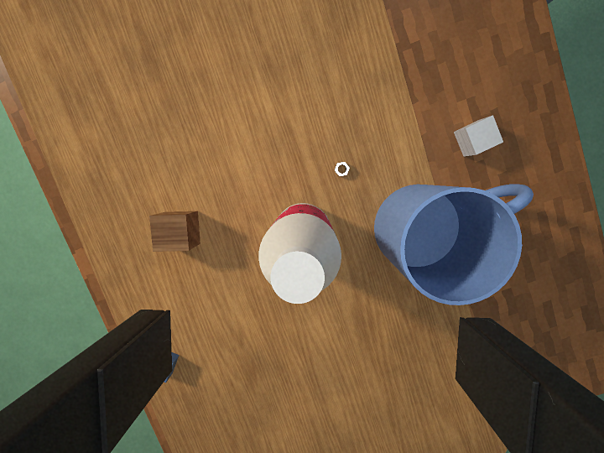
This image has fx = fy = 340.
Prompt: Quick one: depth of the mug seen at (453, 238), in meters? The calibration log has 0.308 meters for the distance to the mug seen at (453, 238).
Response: 0.308 meters

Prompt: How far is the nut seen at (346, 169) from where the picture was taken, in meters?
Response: approx. 0.299 meters

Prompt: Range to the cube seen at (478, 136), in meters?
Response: approx. 0.276 meters

